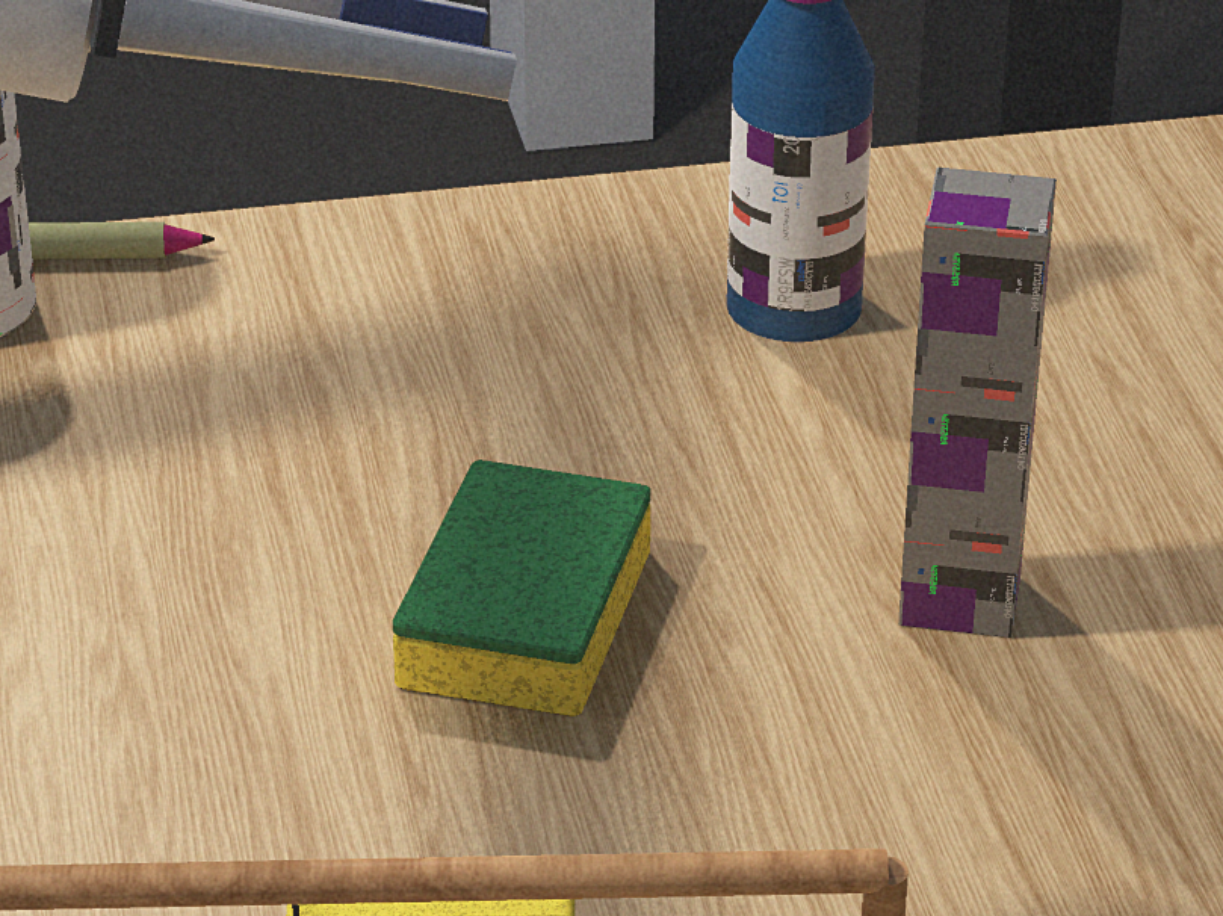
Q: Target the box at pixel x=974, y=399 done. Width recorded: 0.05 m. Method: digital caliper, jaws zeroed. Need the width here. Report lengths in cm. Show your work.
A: Physical size = 5.0 cm (given)
So the width is 5.0 cm.
